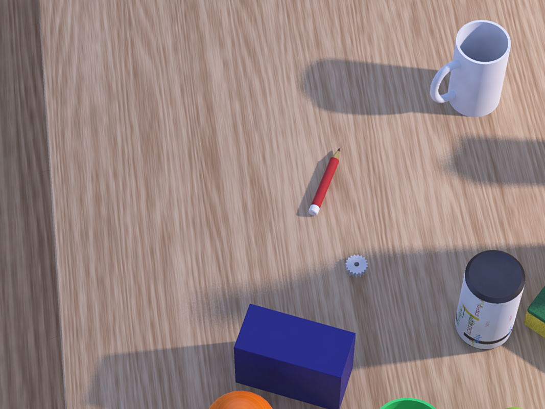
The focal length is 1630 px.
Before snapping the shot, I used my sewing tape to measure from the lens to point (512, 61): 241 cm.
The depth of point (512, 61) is 241 cm.
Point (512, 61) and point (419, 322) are 46 cm apart.
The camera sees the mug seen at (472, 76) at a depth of 228 cm.
